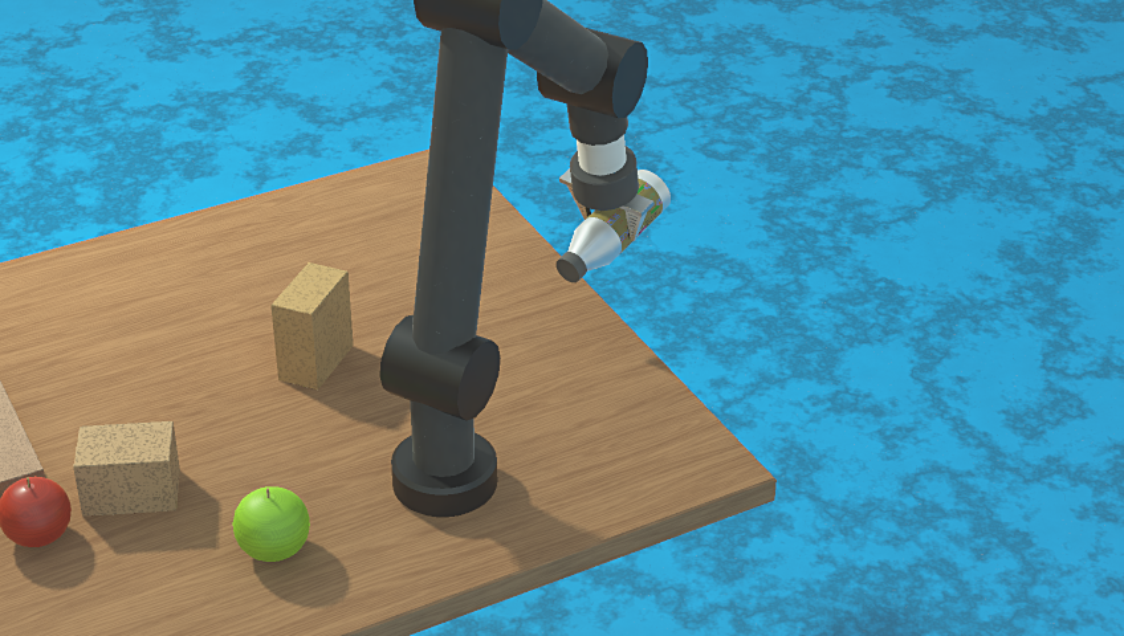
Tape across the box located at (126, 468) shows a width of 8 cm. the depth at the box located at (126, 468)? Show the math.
Physical size = 8.0 cm (your figure)
Edges: (75, 471), (178, 465)
Apparent size = sqrt((178 - 75)**2 + (471 - 465)**2) = 103 px
Focal length ~ 1950 px
Depth = focal length * physical size / apparent size = 1950 * 8.0 / 103 = 151.5 cm
